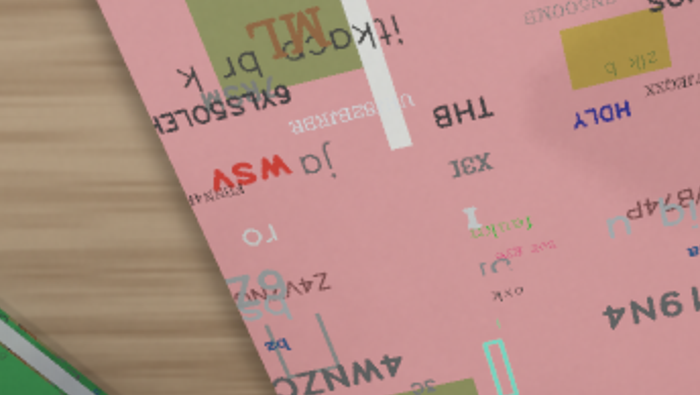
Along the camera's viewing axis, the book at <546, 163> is 22.7 cm out.
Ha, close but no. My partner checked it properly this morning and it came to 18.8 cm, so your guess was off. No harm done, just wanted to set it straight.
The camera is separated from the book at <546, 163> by 18.8 cm.
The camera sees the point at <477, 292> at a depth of 20.2 cm.
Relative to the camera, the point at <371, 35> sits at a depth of 17.8 cm.
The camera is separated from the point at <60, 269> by 21.5 cm.
